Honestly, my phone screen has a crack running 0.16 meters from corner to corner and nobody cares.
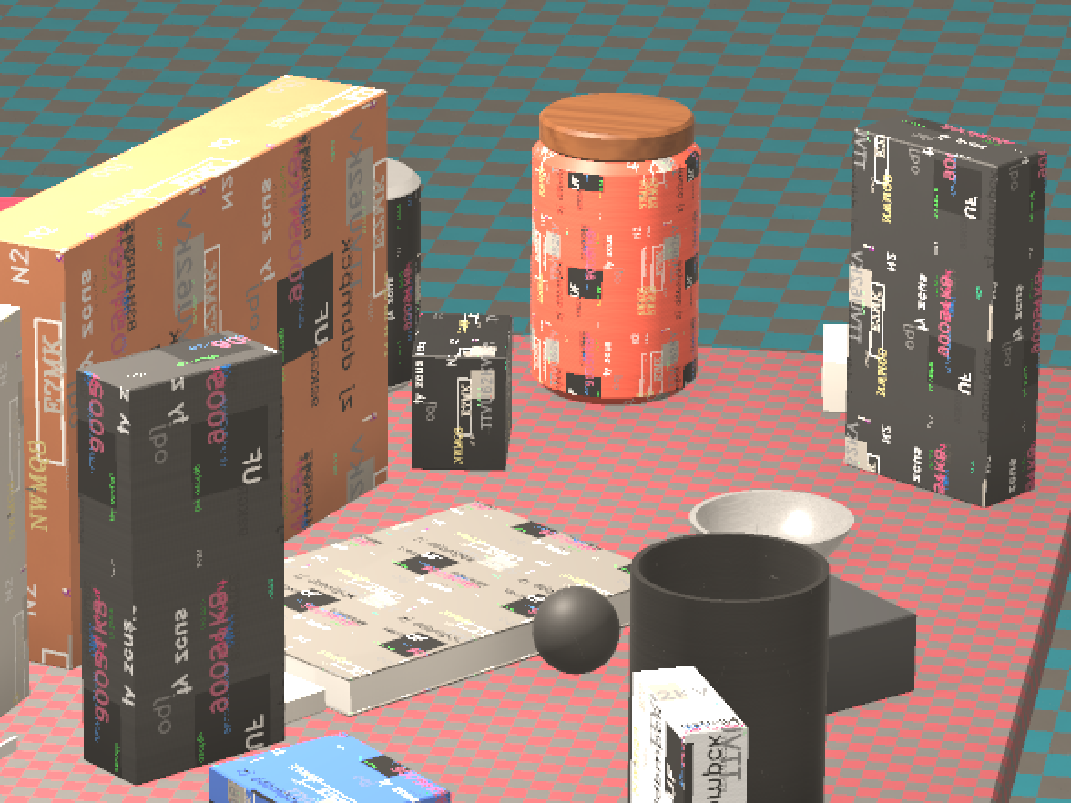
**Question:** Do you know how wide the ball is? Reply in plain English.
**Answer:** Around 0.04 meters, I'd say.

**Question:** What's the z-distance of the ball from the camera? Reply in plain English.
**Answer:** That's 2.71 meters.

